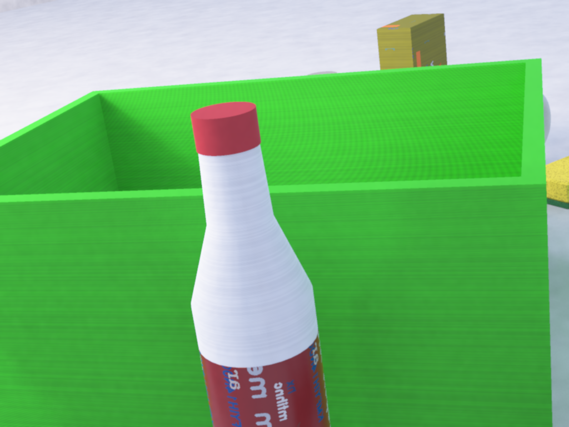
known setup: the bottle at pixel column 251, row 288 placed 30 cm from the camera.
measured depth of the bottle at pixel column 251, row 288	30 cm
